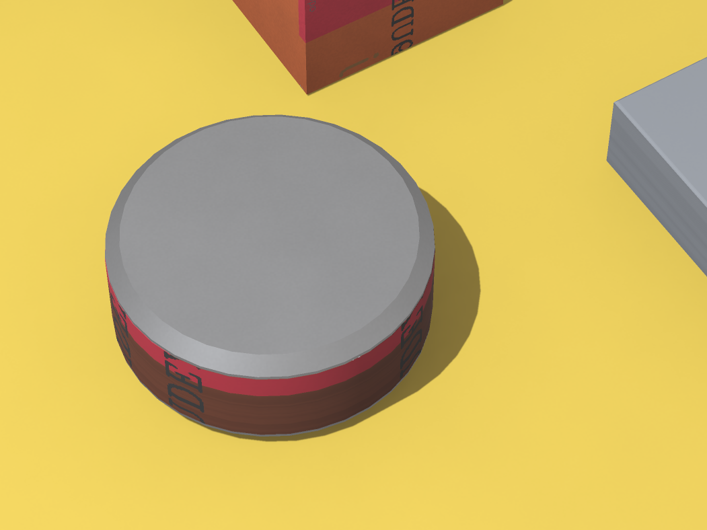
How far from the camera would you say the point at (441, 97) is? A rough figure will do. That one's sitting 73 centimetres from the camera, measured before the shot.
73 centimetres.
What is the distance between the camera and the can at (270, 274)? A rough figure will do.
65 centimetres.
